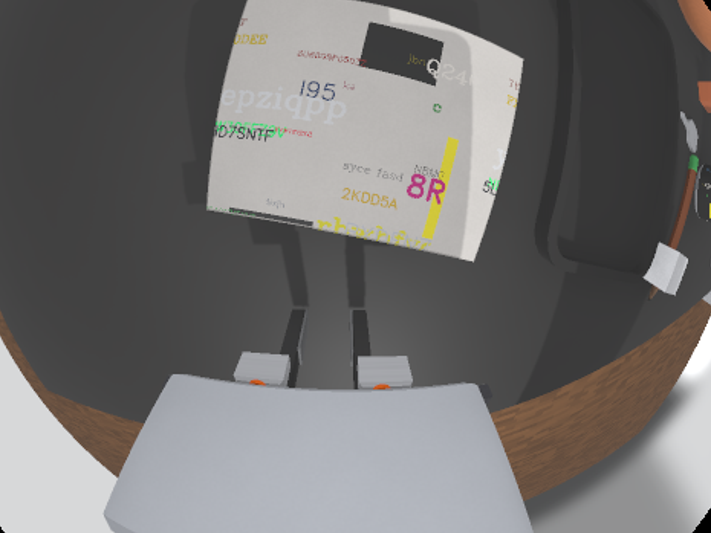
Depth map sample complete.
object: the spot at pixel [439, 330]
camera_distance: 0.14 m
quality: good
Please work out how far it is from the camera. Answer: 0.14 m.
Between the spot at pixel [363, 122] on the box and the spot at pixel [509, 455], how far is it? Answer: 2.495 m.
